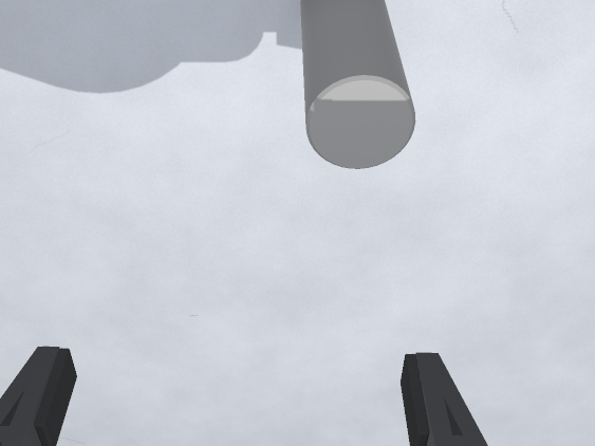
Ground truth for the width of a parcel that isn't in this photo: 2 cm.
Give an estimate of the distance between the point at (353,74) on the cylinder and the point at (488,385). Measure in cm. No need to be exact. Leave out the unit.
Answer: 25
